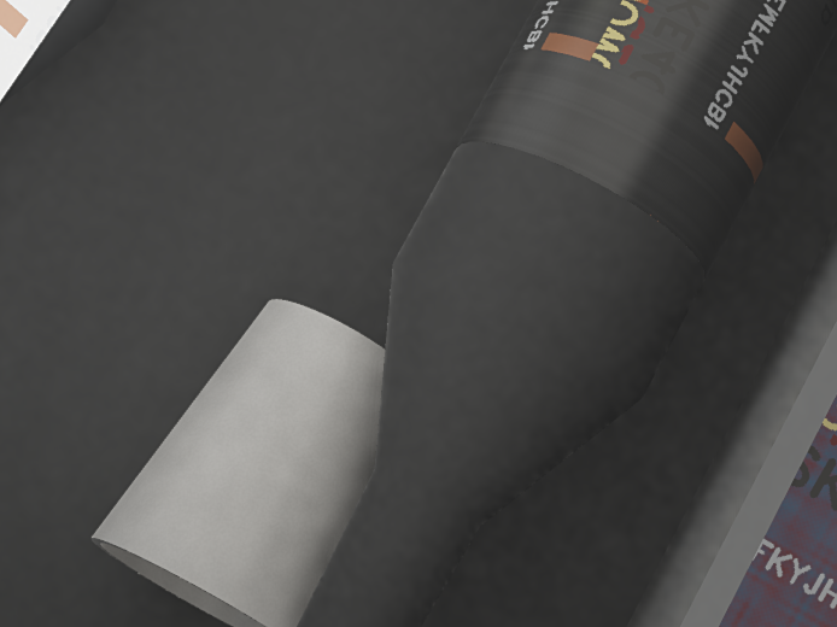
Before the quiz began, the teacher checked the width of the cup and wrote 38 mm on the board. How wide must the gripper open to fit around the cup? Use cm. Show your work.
Actual span = 3.8 cm (as stated)
Answer: 3.8 cm
